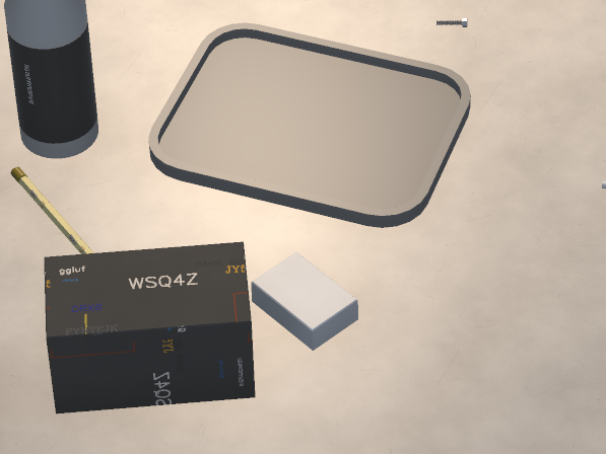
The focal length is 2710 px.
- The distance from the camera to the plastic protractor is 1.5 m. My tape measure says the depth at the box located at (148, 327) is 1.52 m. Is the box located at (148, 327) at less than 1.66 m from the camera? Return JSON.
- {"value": true}
